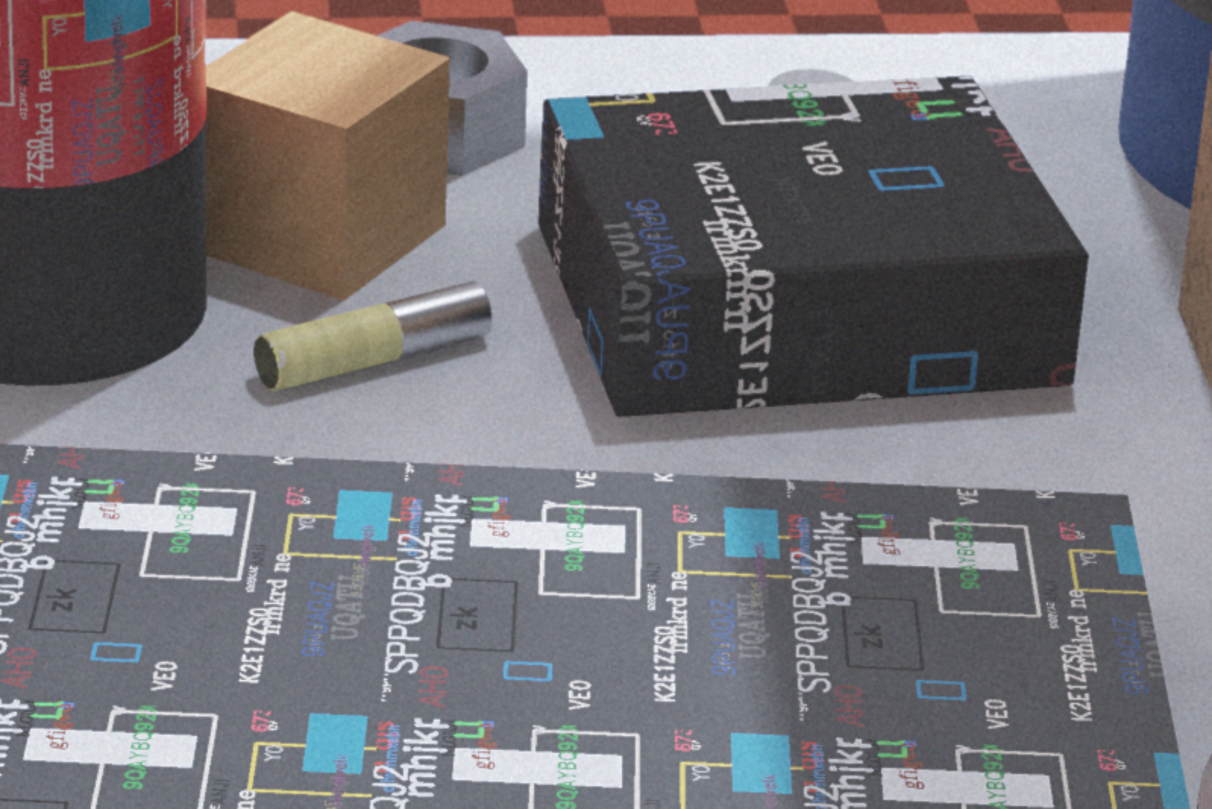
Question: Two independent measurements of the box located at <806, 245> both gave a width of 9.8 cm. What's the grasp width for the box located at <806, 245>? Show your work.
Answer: Physical size = 9.8 cm, as given
There's nothing to calculate: the width is 9.8 cm.
